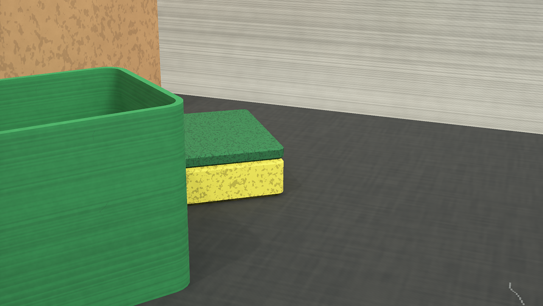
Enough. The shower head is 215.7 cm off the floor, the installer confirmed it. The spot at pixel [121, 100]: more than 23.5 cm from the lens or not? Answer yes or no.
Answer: yes
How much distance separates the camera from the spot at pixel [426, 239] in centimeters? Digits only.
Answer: 29
